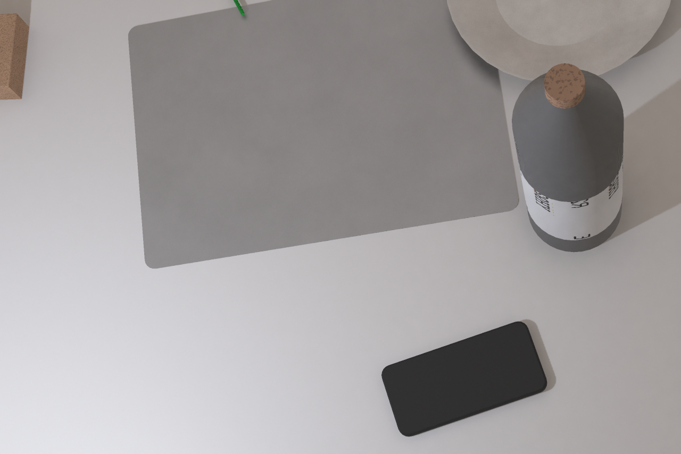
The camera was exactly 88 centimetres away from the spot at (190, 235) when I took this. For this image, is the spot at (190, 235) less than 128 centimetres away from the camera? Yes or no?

yes

